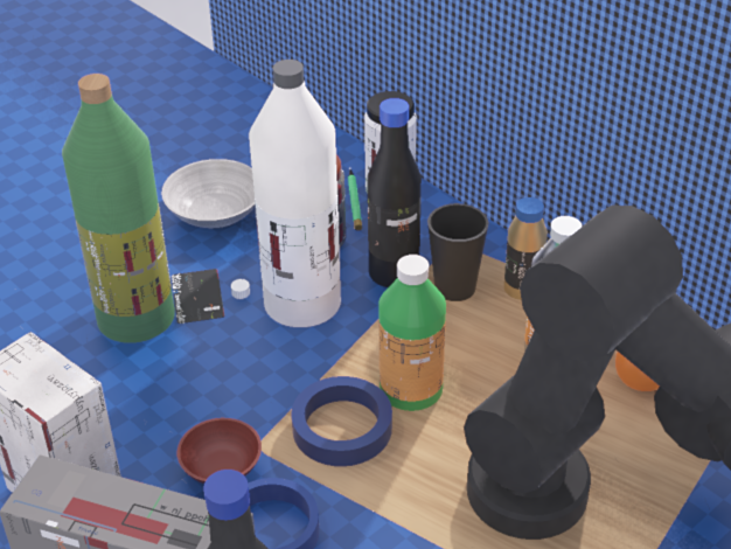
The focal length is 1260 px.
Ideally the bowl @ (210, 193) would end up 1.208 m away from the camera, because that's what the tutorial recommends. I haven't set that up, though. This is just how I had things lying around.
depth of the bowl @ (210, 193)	1.592 m
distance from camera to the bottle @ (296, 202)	1.295 m
